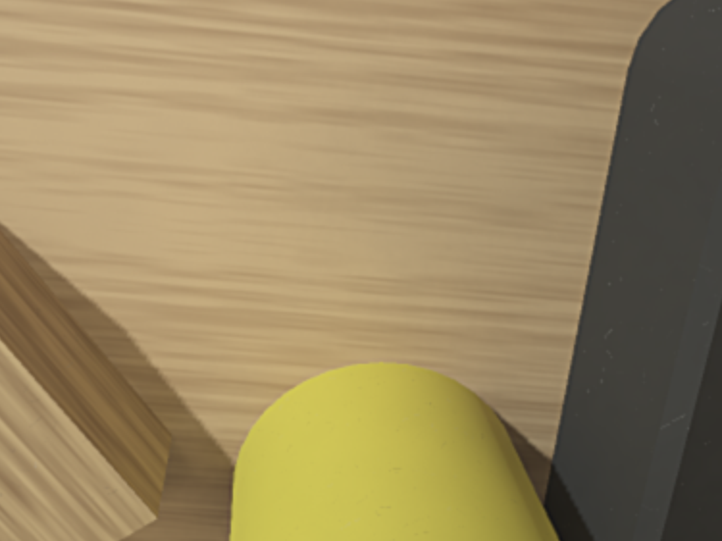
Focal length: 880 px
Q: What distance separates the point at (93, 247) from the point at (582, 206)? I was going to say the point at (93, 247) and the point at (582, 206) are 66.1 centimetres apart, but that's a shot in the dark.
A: About 13.7 centimetres.
